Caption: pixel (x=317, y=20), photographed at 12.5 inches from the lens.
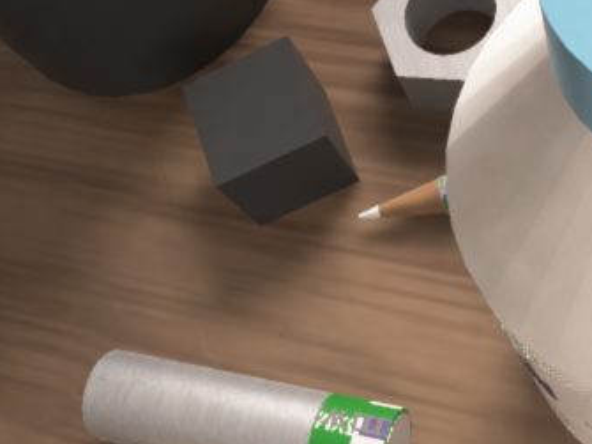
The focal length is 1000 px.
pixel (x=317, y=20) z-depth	12.5 inches
